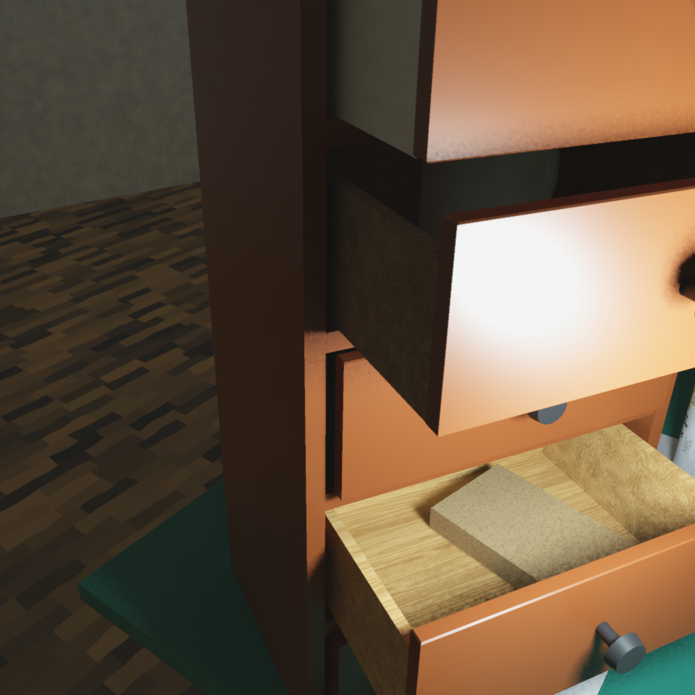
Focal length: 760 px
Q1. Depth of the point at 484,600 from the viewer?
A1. Around 59.1 cm.

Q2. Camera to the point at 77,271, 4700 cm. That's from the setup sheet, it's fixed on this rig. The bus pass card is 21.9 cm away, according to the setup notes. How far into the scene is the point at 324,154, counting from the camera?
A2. Around 39.9 cm.

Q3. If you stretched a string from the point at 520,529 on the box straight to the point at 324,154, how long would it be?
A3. Around 37.2 cm.

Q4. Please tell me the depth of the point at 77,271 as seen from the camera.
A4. I think there's been a mix-up: it looks like 325.2 cm, not 4700 cm.

